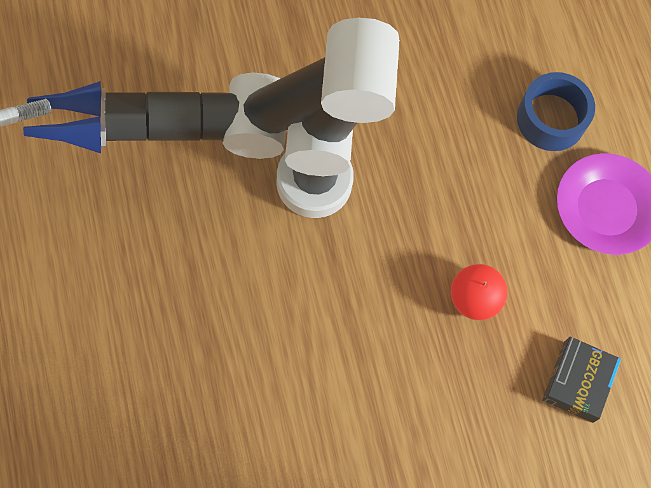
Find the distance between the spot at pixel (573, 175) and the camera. 145.9 centimeters
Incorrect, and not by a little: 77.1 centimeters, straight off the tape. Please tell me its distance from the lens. 77.1 centimeters
